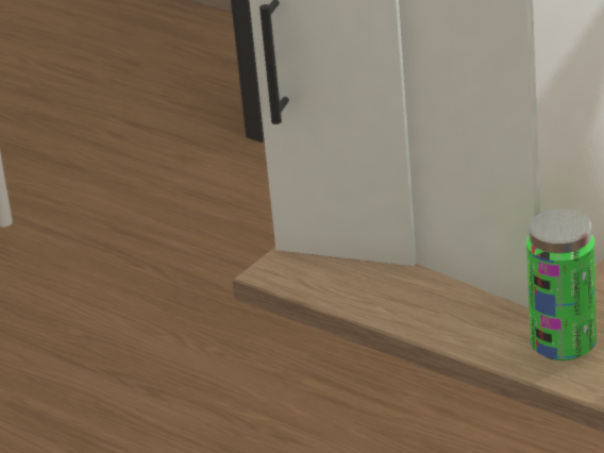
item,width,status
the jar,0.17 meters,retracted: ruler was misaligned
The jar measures 0.07 meters across.
